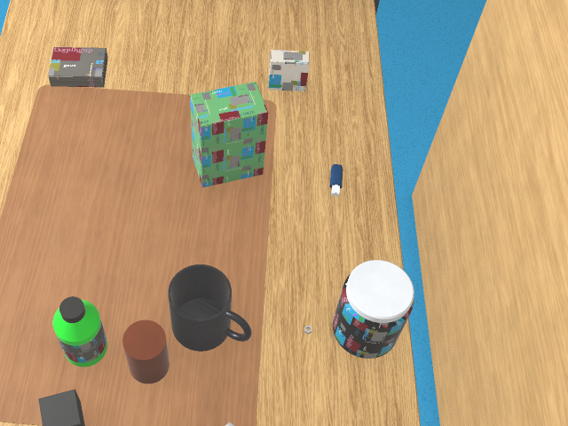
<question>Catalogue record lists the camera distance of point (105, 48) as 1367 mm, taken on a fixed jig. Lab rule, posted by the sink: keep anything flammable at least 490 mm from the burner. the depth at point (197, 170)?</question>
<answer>1259 mm</answer>
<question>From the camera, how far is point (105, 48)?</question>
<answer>1367 mm</answer>
